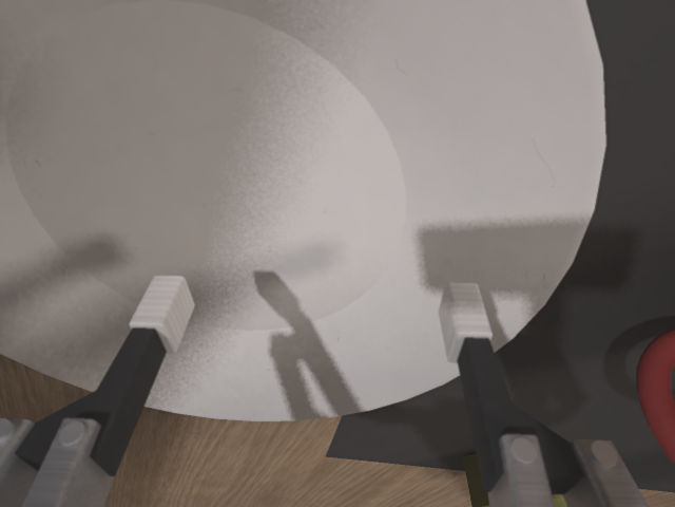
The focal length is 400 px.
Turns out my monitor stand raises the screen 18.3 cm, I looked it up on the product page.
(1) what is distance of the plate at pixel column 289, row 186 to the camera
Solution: Looks like 13.5 cm.
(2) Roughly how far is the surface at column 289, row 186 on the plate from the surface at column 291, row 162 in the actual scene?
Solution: That's roughly 0.9 cm.
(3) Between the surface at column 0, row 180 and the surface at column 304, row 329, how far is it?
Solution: Around 12.5 cm, point to point.
